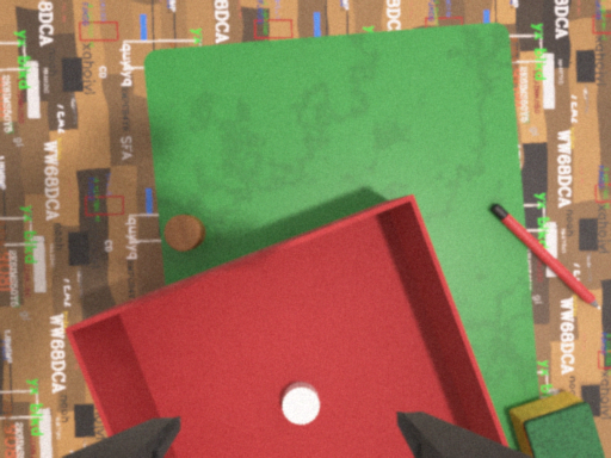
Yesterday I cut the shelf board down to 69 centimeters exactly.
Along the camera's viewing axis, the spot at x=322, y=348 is 36.6 centimeters out.
